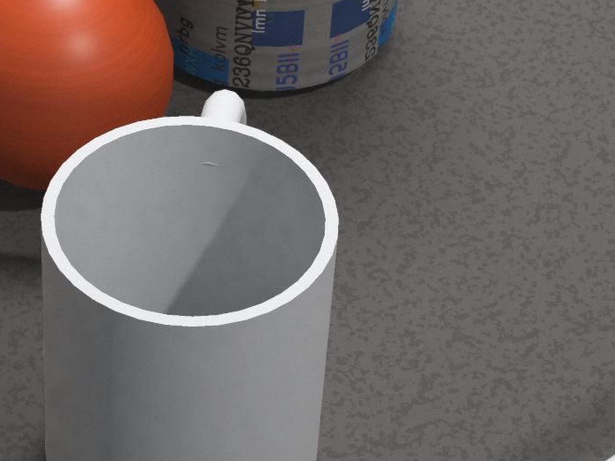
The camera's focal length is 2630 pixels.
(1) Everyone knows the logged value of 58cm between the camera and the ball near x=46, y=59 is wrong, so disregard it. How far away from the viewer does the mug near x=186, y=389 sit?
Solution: 59.7cm or so.
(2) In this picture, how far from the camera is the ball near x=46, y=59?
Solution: Looks like 68.1cm.
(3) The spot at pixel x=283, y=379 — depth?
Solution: It's about 60.8cm away.
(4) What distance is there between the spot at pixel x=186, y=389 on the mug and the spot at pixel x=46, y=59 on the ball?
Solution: Around 12.3cm, point to point.
